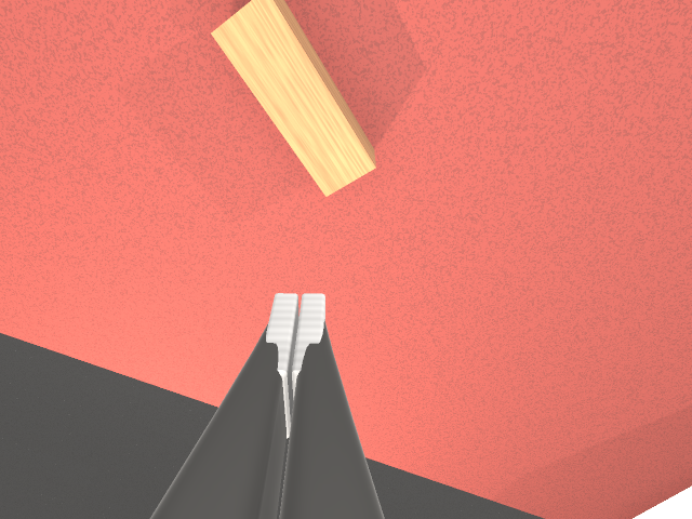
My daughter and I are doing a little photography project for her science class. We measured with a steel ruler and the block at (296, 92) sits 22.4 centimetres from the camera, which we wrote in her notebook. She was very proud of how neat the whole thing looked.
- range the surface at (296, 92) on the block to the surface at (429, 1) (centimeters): 9
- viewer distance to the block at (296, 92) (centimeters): 22.4
